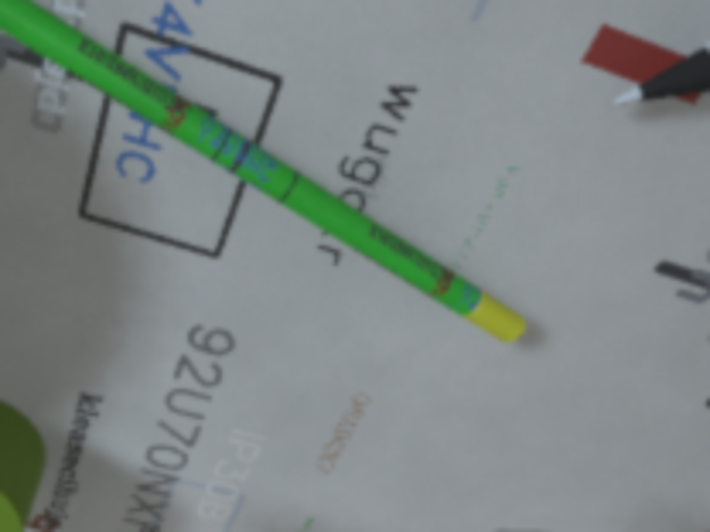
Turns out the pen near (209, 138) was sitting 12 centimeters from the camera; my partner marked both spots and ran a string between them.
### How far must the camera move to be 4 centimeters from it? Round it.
8 centimeters.

